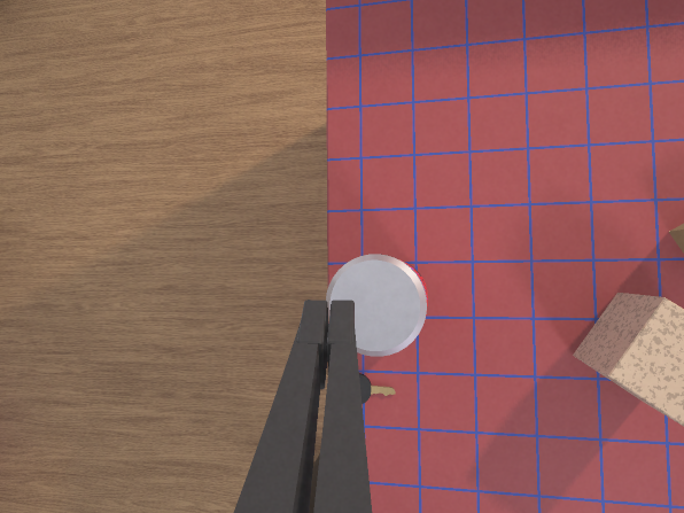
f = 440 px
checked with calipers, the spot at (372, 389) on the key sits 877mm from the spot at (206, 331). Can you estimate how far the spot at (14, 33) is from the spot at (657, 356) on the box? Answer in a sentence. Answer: A straight line from the spot at (657, 356) on the box to the spot at (14, 33) would be 1766mm long.
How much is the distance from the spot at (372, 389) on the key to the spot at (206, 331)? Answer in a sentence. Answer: The direct distance between the spot at (372, 389) on the key and the spot at (206, 331) works out to 877mm.
